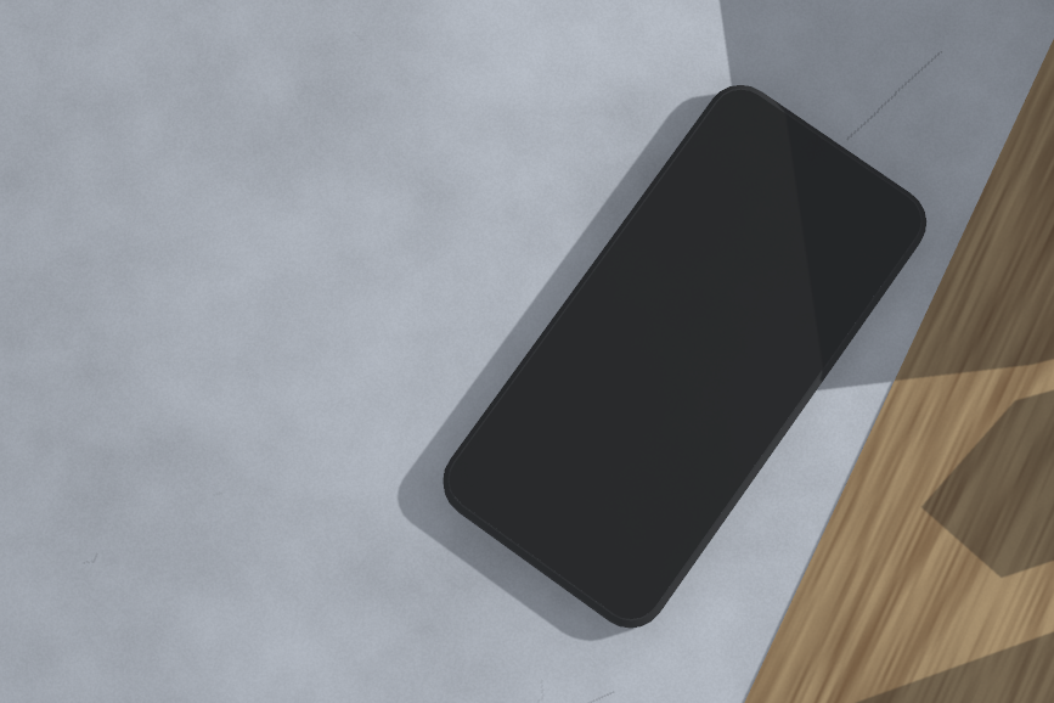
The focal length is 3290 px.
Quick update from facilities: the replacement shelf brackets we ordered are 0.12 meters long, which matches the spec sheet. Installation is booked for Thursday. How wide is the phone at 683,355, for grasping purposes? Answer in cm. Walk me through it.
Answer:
Distance from the camera ≈ 99.1 cm
Edges: (580, 280), (789, 427)
Apparent size = √((789 − 580)² + (427 − 280)²) = 256 px
Actual size = distance from the camera × apparent size / focal length = 99.1 × 256 / 3290 = 7.7 cm
